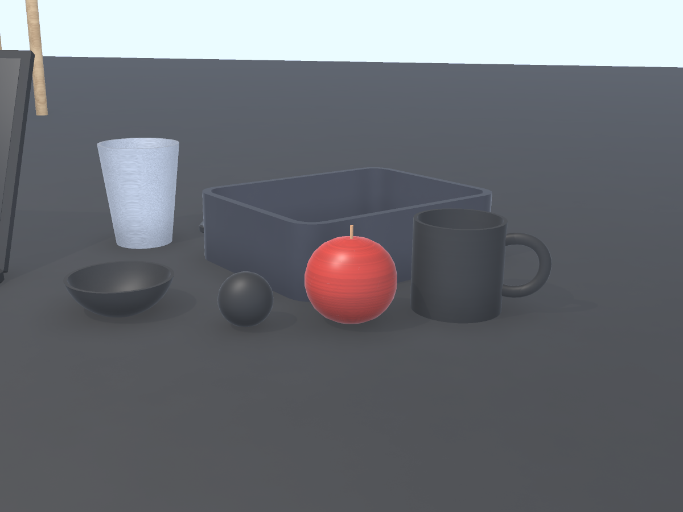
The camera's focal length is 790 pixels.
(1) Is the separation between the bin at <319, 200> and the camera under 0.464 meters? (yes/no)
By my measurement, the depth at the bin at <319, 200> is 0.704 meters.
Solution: no
